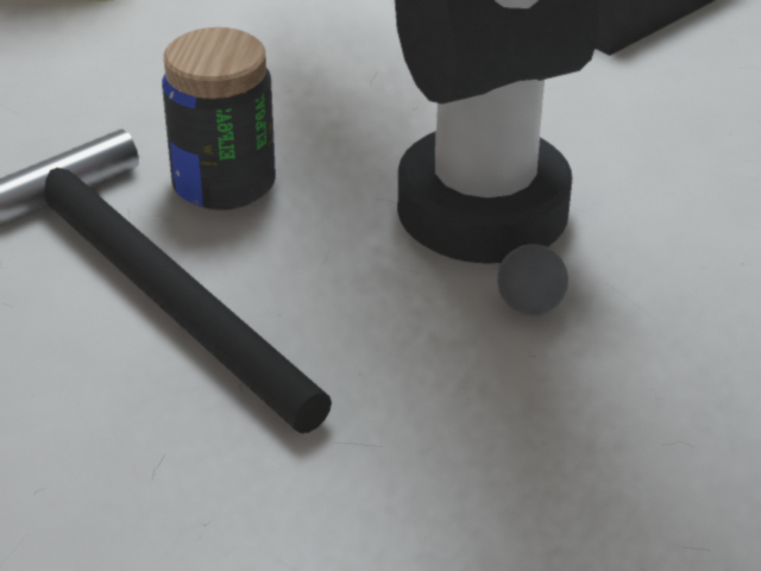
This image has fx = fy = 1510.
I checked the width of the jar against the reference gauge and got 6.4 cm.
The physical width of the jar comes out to 6.4 cm.
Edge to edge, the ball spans 3.9 cm.
